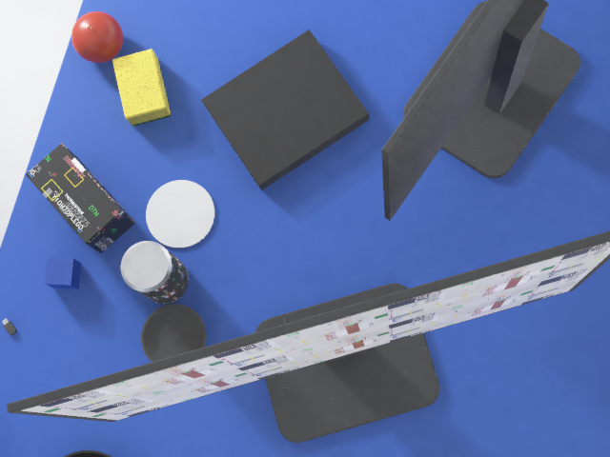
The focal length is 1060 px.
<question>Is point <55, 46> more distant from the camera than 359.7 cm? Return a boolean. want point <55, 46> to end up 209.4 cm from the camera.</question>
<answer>False</answer>
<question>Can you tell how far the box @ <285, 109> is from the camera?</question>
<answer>146.7 cm</answer>
